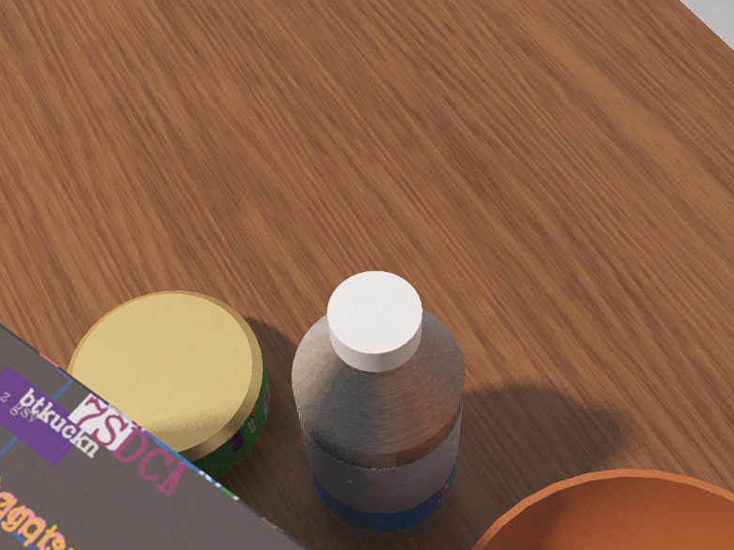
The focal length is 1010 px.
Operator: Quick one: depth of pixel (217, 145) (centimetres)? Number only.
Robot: 54.1
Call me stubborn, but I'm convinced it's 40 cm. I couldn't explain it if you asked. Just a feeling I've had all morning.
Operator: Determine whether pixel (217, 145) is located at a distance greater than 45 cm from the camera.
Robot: yes
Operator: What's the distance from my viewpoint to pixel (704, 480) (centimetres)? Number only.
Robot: 43.4
